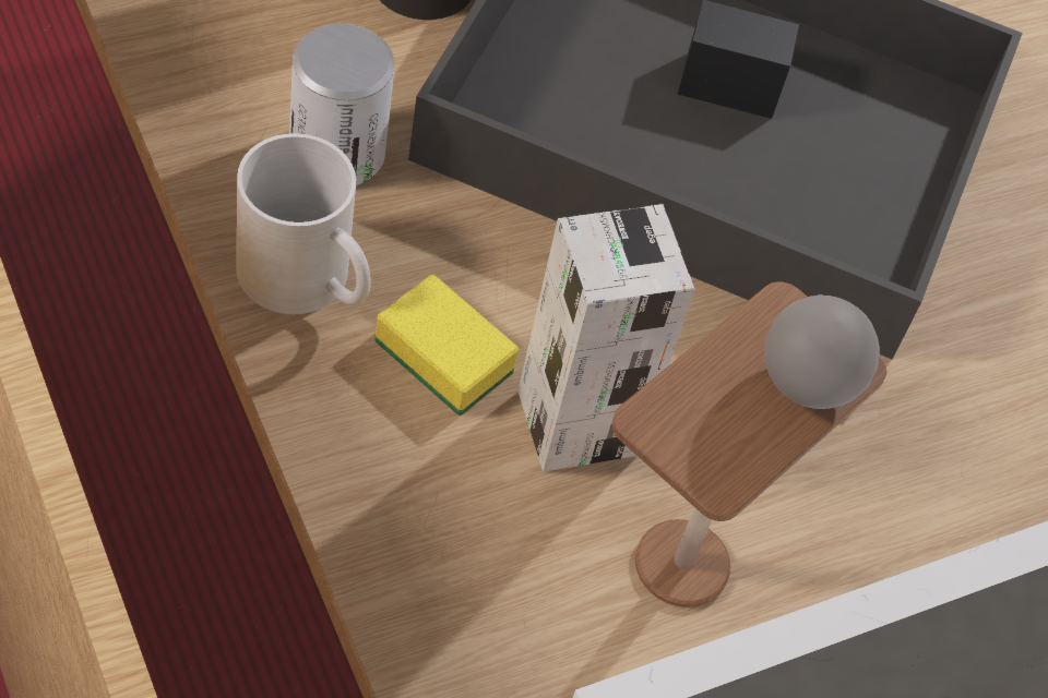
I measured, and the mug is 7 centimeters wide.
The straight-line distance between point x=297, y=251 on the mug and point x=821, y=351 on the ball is 35 centimeters.
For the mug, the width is 7 centimeters.
